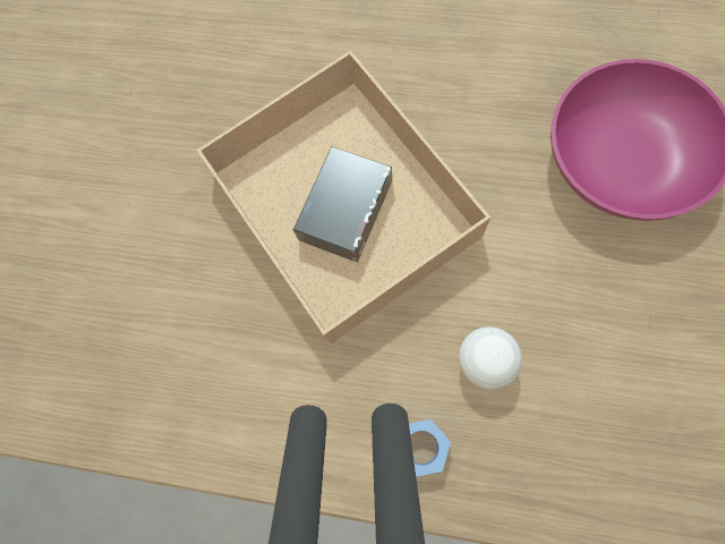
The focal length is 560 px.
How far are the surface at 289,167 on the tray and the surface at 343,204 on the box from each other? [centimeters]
6.6
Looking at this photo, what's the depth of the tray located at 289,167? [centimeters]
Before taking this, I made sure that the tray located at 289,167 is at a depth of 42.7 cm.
42.7
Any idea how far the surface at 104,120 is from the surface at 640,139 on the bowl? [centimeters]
41.8
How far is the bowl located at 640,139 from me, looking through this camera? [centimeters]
41.2
